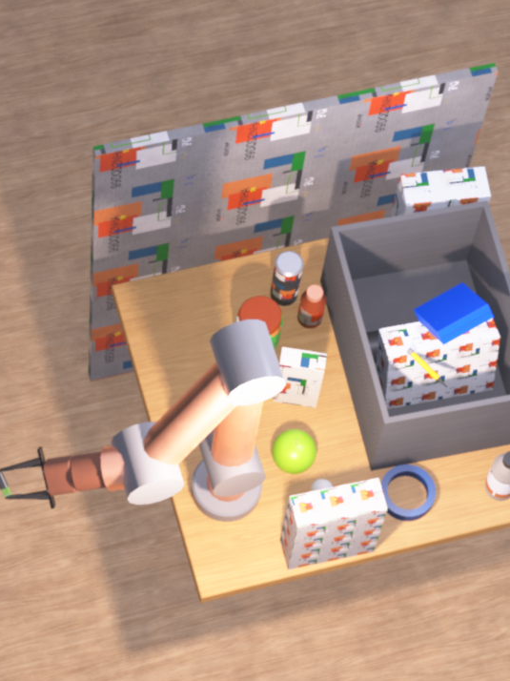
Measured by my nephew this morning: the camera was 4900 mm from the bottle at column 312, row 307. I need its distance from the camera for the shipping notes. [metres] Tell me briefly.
I'll go with the given 4.9 m.
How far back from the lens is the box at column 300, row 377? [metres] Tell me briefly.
4.78 m from the camera.
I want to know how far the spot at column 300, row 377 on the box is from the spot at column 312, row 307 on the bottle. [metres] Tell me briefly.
Straight line: 0.18 m.
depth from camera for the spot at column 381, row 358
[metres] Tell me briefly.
It's 4.83 m away.
